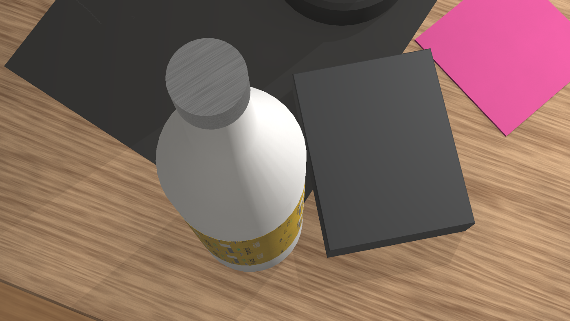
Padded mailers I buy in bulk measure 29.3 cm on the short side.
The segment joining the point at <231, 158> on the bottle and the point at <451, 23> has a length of 32.8 cm.
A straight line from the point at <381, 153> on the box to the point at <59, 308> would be 104.9 cm long.
